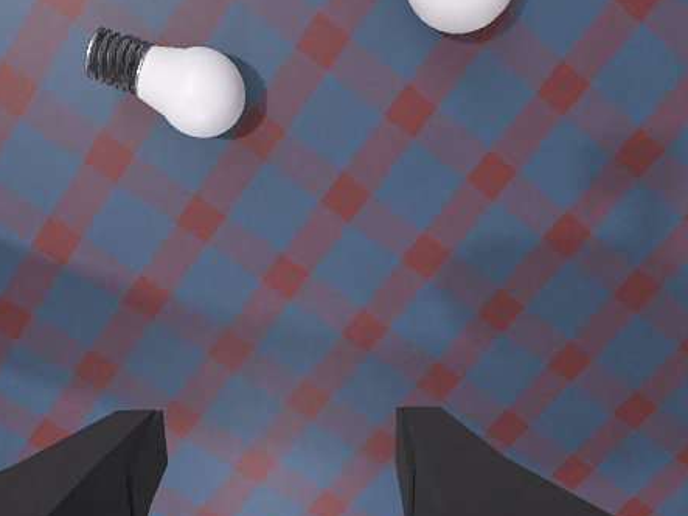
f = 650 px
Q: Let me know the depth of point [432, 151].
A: That's 361mm.
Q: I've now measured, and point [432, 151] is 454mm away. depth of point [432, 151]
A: 454mm, going by the figure you gave.
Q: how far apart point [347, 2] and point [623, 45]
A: It comes to 186mm.
